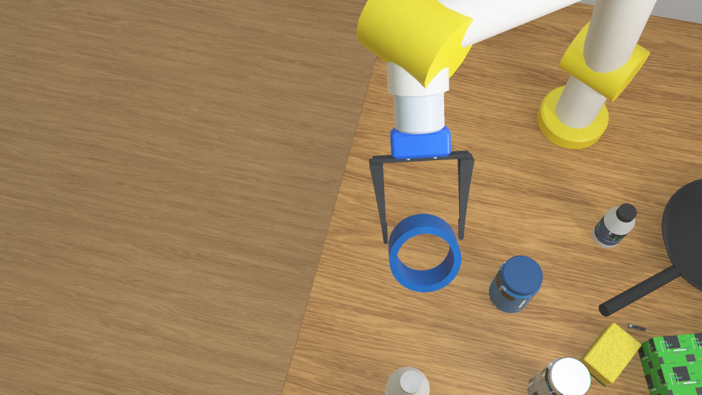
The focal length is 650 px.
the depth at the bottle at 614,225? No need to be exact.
around 110 centimeters

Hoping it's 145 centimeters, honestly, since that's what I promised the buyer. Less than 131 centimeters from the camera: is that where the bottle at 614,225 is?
yes

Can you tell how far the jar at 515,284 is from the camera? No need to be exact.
around 103 centimeters

